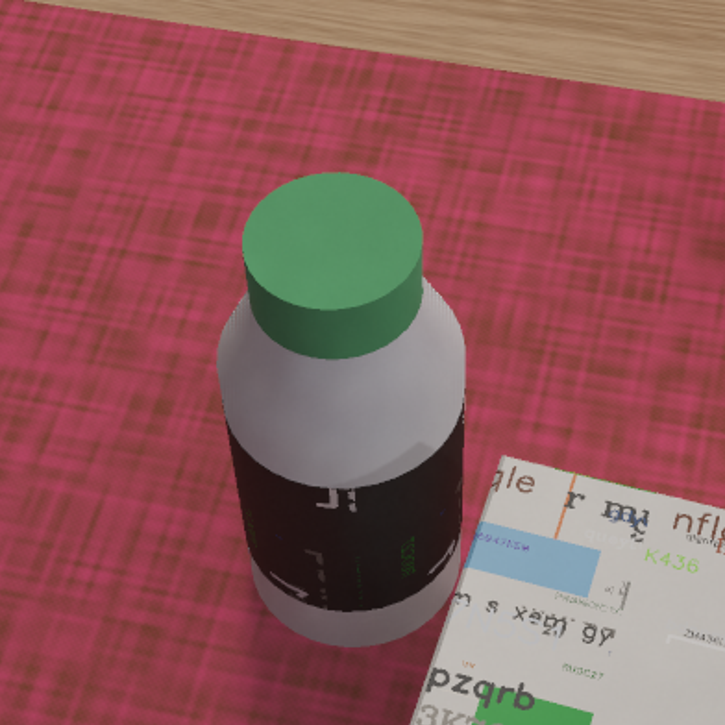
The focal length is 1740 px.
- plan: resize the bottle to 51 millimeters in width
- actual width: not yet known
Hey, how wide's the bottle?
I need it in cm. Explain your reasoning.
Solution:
Distance ≈ 31.1 cm
Opposite edges: (224, 409), (463, 409)
Size in the image = 463 - 224 = 239 px
Real size = distance × size in the image / focal length = 31.1 × 239 / 1740 = 4.3 cm
